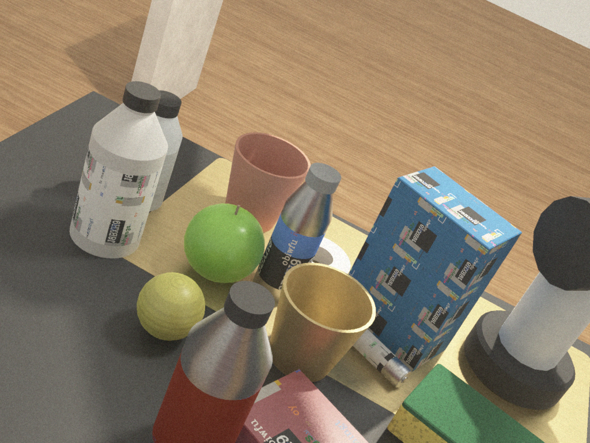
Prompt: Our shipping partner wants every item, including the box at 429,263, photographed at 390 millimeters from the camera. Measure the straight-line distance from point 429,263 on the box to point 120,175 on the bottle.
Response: roughly 282 millimeters

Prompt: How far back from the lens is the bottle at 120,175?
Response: roughly 643 millimeters

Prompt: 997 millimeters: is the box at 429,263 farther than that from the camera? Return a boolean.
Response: false

